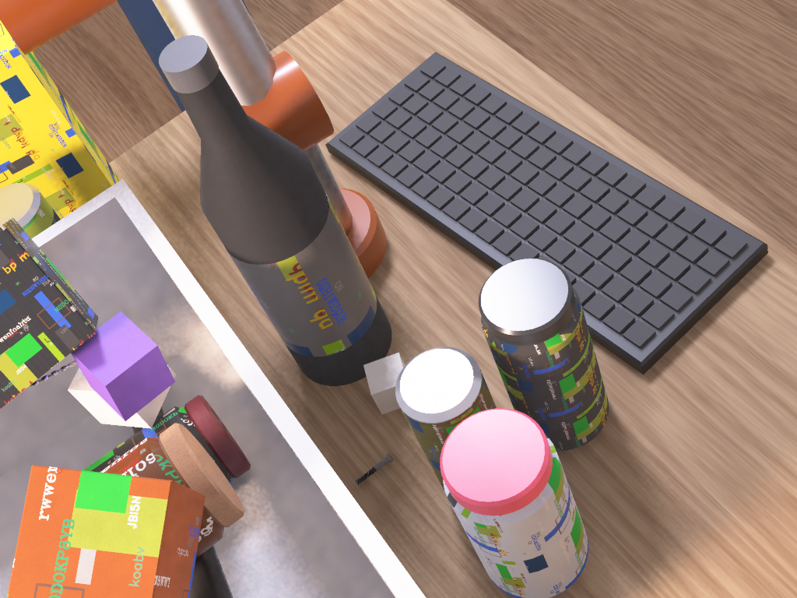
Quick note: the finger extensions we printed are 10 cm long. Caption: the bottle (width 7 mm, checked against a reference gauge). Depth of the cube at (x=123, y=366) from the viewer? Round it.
~80 cm

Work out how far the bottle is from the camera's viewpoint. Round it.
~79 cm

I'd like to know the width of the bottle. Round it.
I think there's been a mix-up: it looks like 7 cm, not 7 mm.

